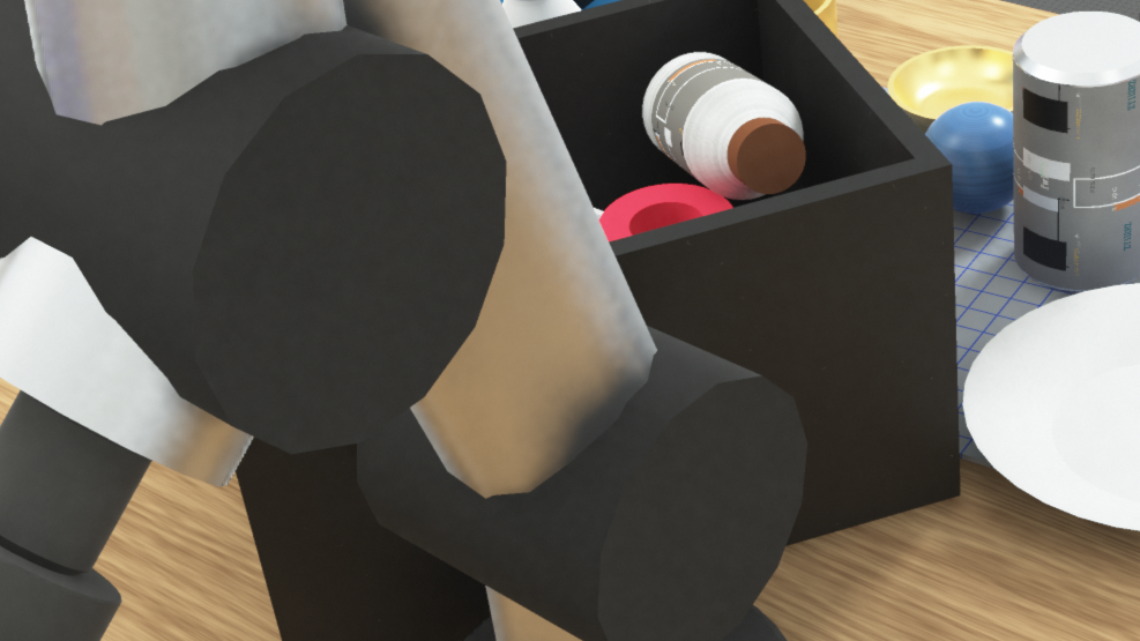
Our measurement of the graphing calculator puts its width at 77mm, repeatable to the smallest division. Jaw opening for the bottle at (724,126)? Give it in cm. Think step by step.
Depth: about 93.0 cm
Opposite edges: (691, 173), (760, 81)
Apparent size = sqrt((760 - 691)^2 + (173 - 81)^2) = 115 px
Focal length: about 2190 px
Physical size = depth * apparent size / focal length = 93.0 * 115 / 2190 = 4.9 cm
